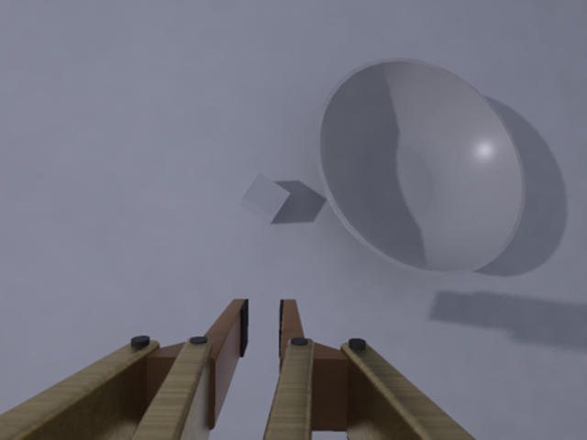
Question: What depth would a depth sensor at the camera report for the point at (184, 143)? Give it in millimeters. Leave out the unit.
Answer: 246

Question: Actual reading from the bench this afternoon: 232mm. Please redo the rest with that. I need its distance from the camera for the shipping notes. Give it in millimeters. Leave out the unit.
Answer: 232

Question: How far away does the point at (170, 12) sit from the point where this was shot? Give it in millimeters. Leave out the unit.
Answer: 254

